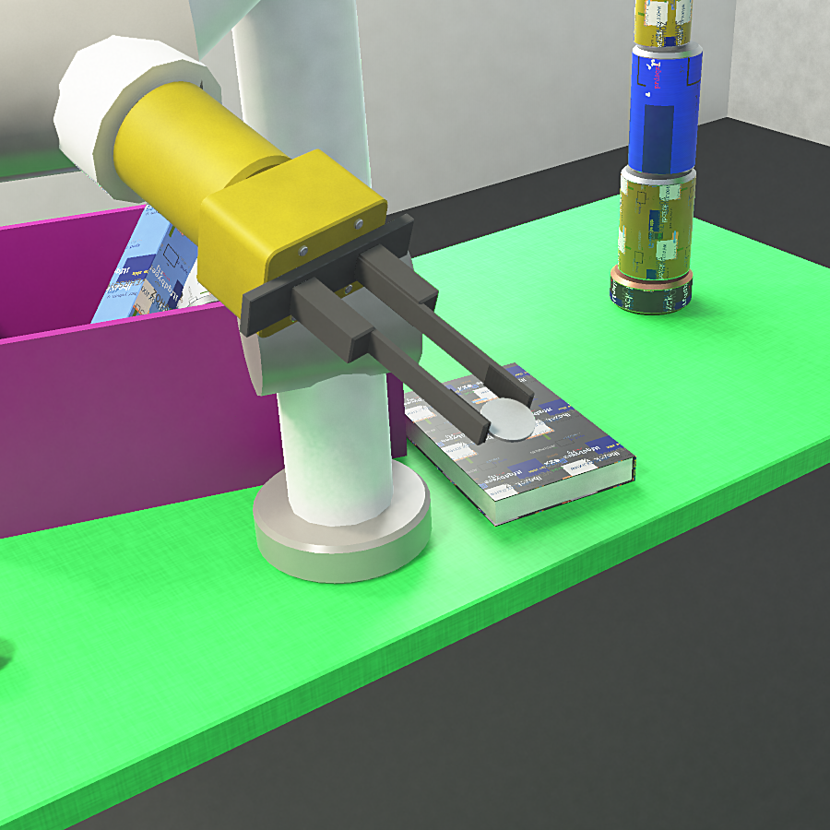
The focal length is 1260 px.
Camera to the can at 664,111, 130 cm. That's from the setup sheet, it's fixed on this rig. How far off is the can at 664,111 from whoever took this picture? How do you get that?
Depth ≈ 130.0 cm, as given
So the depth is 130.0 cm.
